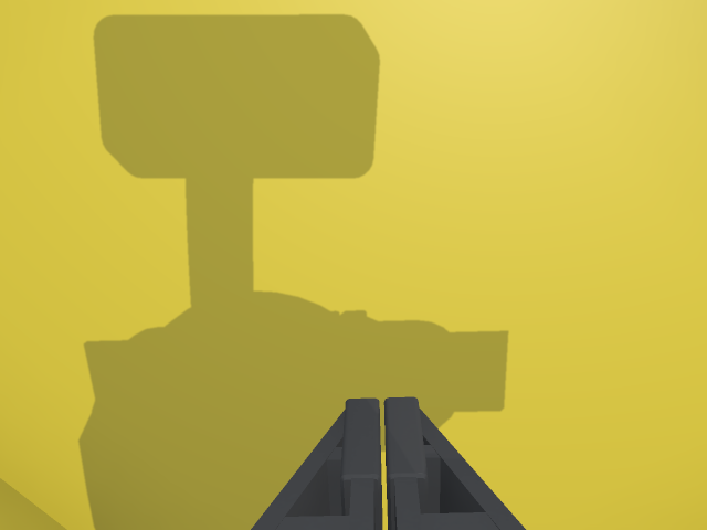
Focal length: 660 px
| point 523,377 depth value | 17 cm |
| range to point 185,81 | 15 cm |
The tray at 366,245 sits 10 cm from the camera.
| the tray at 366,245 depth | 10 cm |
